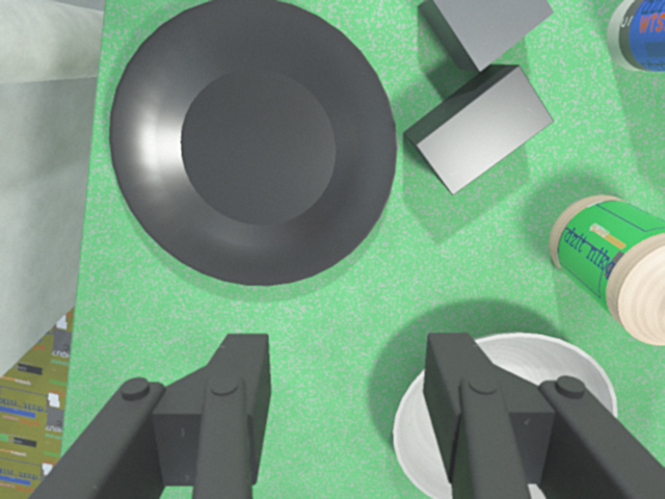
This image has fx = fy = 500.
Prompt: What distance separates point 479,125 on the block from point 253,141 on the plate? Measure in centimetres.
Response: 15.6 cm

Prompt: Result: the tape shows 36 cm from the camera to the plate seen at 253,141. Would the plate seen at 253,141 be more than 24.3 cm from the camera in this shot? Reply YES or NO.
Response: YES

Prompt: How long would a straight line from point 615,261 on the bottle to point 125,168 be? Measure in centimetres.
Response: 33 cm

